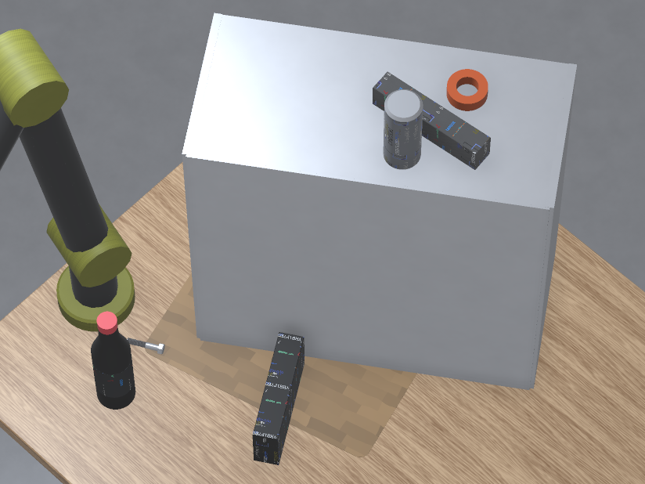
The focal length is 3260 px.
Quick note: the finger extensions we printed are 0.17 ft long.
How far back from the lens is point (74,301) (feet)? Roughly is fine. 17 ft.
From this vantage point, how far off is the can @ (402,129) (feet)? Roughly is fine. 15 ft.
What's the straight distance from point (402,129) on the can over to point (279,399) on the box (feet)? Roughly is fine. 2 ft.
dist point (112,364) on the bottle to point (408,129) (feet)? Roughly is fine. 2 ft.
